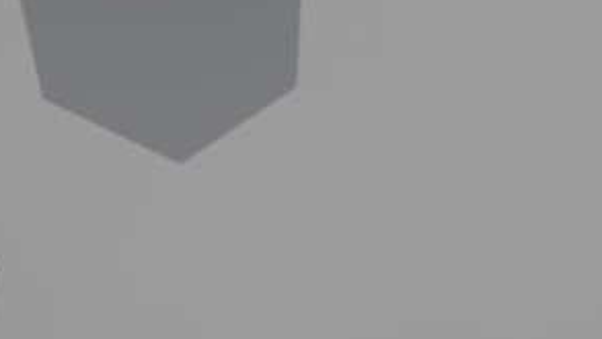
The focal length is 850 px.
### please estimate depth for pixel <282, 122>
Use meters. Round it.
0.13 m.

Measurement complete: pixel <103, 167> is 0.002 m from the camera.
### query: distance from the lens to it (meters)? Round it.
It looks closer to 0.14 m, so I'd double-check that 0.002 m.

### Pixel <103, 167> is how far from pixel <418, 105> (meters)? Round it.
0.05 m.

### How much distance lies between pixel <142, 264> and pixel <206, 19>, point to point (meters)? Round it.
0.04 m.

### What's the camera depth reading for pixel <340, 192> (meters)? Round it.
0.14 m.

